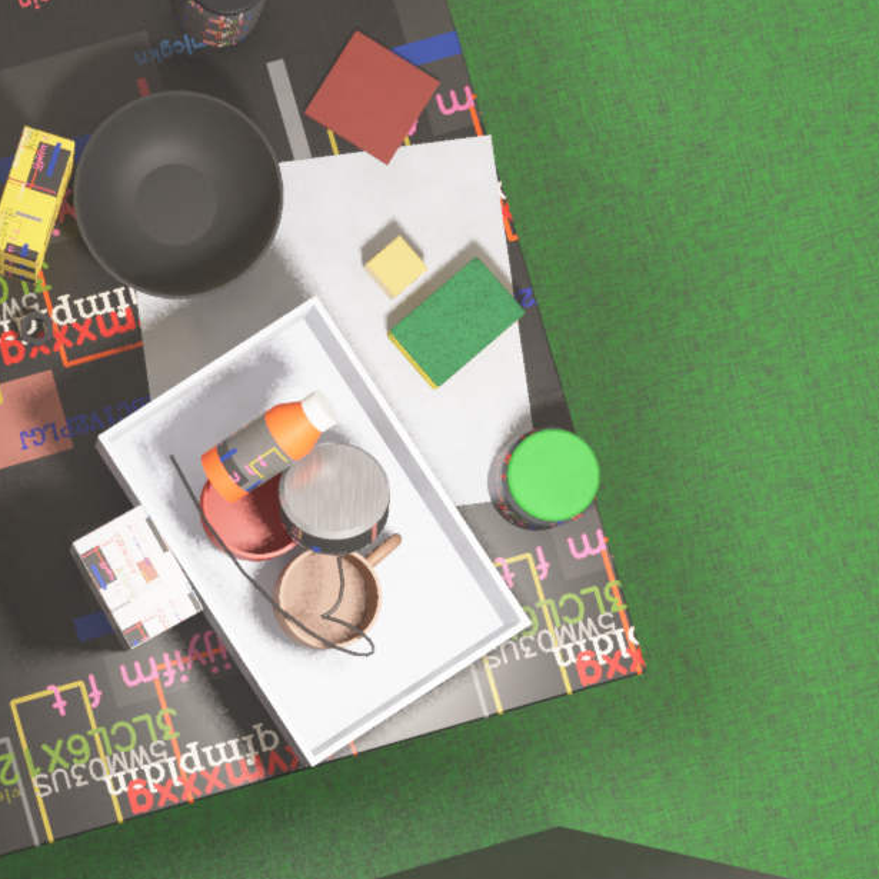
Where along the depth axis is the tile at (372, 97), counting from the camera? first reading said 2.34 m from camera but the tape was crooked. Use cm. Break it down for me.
True size: about 7.8 cm
Opposite edges: (331, 72), (413, 124)
Size in the image = sqrt((413 - 331)^2 + (124 - 72)^2) = 97 px
Focal length: about 3980 px
Depth = focal length * true size / size in the image = 3980 * 7.8 / 97 = 320.0 cm
